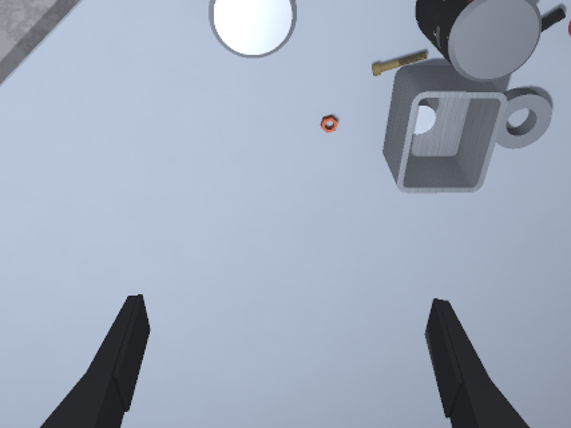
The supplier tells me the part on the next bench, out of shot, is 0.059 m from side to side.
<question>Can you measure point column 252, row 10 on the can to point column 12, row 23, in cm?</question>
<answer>114.8 cm</answer>
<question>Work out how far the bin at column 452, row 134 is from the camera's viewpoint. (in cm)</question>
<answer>59.9 cm</answer>
